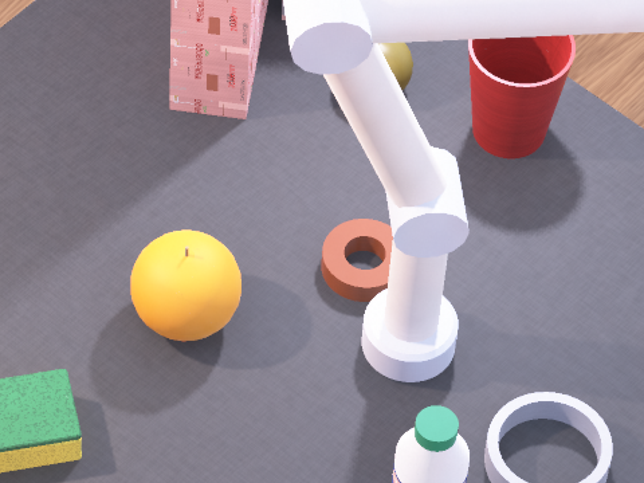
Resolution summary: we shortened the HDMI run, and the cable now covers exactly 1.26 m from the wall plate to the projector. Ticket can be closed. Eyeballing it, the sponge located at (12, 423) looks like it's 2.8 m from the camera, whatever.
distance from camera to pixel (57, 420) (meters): 2.37
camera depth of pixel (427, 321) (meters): 2.41
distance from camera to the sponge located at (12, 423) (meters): 2.37
